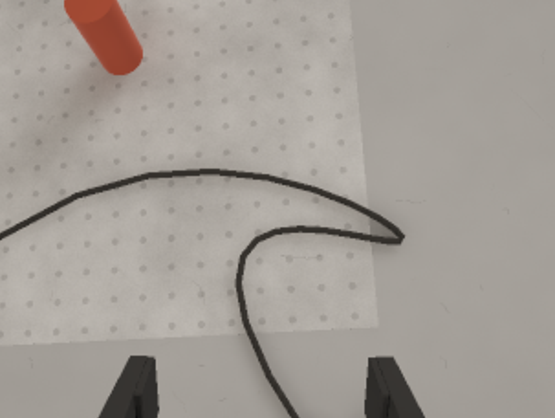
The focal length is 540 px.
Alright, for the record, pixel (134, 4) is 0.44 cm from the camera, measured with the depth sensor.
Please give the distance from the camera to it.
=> 0.44 cm can't be right. It looks like about 29.7 cm.
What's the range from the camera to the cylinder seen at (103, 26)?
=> About 24.9 cm
